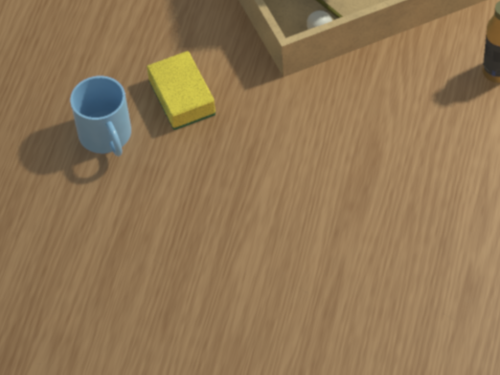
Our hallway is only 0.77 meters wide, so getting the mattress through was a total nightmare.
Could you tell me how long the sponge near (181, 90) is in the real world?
About 0.11 meters.
